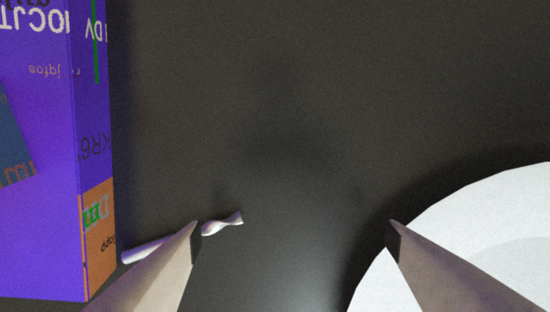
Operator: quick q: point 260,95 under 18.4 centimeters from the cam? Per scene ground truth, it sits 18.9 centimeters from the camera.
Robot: Nope
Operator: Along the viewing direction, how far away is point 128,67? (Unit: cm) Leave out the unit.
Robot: 18.6
